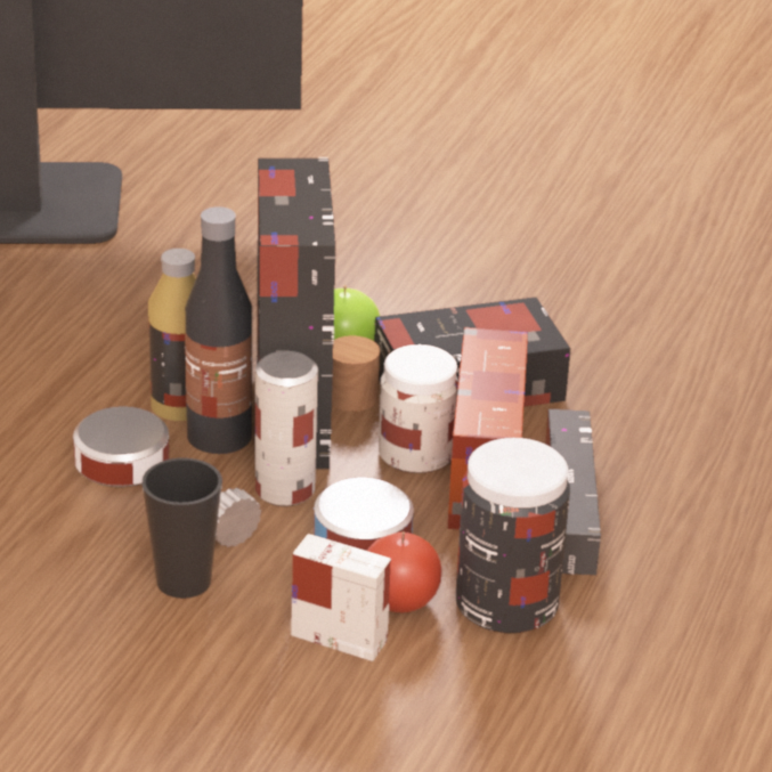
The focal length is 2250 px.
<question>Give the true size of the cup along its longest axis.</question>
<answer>0.4 ft.</answer>
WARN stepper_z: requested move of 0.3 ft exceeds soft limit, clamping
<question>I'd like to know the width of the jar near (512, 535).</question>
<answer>Just about 0.3 ft.</answer>
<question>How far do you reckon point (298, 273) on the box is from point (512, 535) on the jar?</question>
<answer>Looks like 1 ft.</answer>
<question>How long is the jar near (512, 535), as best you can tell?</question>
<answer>Roughly 0.5 ft at its longest.</answer>
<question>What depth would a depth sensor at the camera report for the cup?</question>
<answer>It's roughly 6 ft from the lens.</answer>
